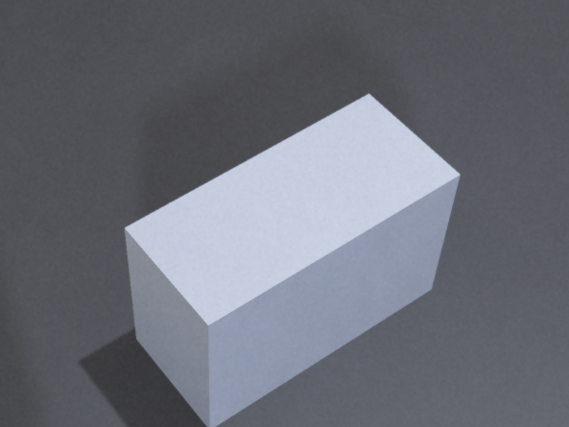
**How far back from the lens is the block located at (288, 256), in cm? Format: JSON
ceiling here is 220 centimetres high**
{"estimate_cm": 20.1}

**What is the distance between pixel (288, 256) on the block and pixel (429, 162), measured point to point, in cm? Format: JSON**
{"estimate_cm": 3.4}

